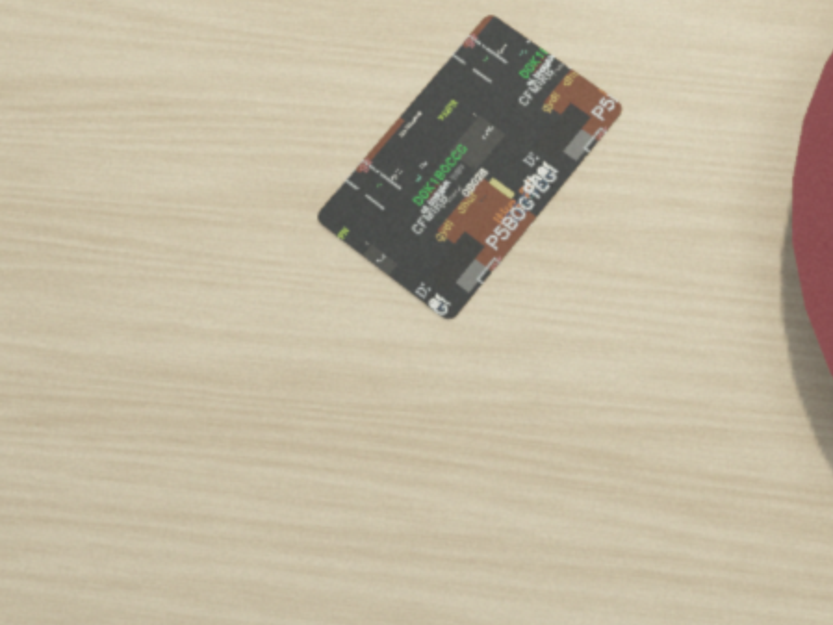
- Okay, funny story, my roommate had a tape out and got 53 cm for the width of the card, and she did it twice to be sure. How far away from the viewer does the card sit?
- The camera is 496 mm from the card.
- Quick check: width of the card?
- Roughly 53 mm. The 53 cm figure must have the wrong number or unit.
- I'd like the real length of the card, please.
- 85 mm end to end.
